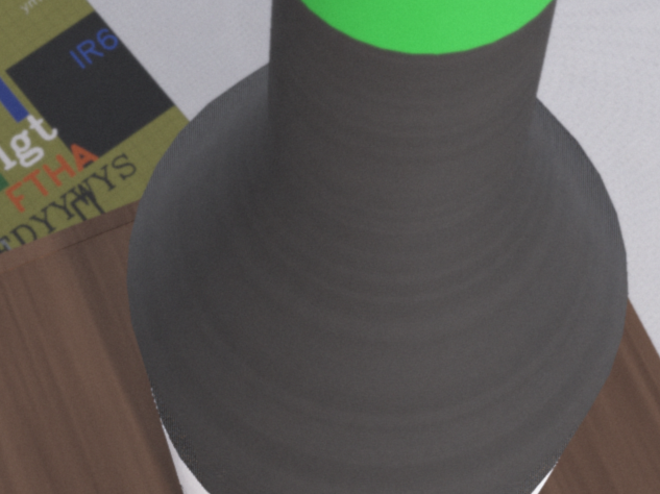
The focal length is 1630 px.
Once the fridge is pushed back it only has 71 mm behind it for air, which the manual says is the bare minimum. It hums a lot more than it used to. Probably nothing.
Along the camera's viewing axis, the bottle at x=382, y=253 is 195 mm out.
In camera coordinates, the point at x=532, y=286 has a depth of 211 mm.
